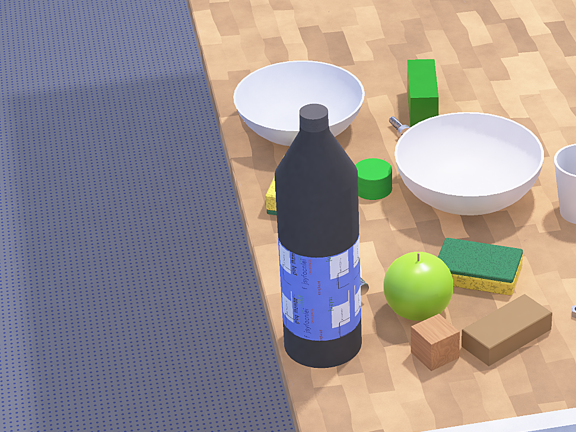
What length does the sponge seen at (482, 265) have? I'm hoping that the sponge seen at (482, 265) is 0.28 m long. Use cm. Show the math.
Depth ≈ 213.8 cm
Edges: (442, 260), (519, 272)
Apparent size = √((519 - 442)² + (272 - 260)²) = 78 px
Focal length ≈ 1830 px
True size = depth · apparent size / focal length = 213.8 · 78 / 1830 = 9.1 cm
